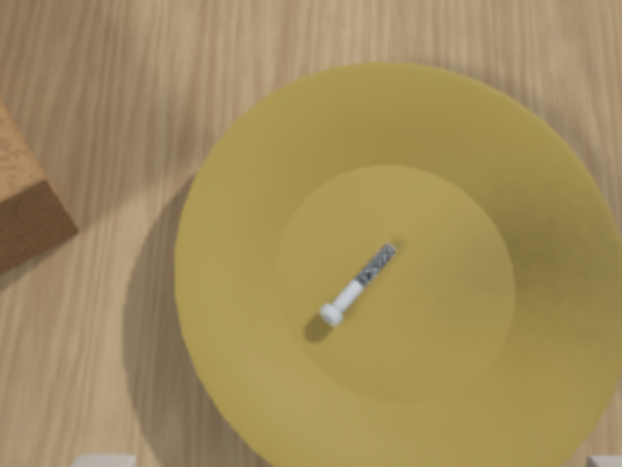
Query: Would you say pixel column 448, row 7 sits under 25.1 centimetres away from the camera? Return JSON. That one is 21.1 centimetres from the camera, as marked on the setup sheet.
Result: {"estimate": true}
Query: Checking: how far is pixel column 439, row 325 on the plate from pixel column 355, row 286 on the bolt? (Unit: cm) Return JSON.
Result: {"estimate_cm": 2.6}
